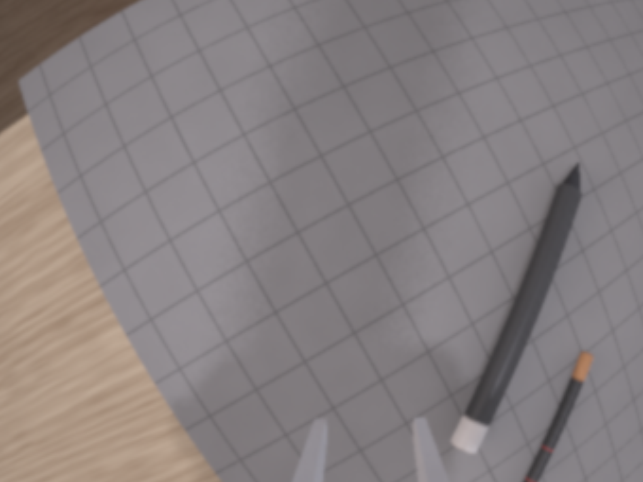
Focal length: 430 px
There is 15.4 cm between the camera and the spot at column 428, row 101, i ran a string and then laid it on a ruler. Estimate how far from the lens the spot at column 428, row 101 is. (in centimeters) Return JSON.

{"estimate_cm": 15.4}

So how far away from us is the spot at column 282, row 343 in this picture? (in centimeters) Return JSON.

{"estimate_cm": 14.4}

